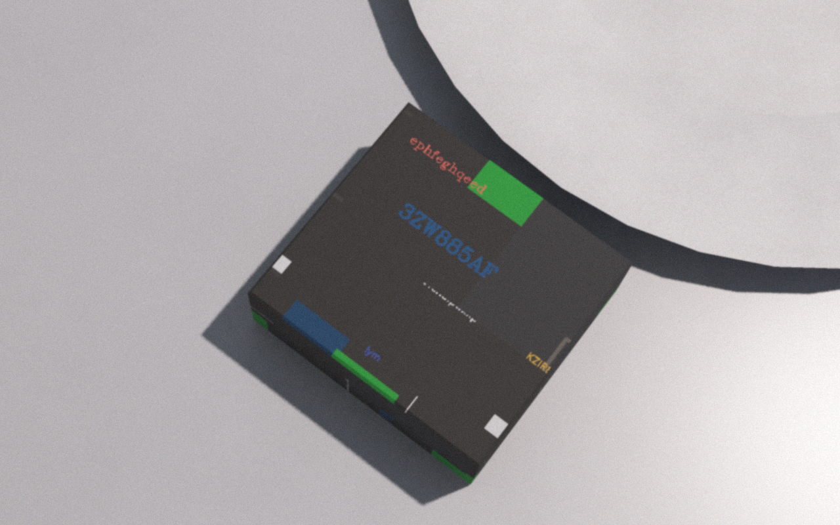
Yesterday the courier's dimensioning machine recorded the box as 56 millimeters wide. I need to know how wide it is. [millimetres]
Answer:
56 millimeters.
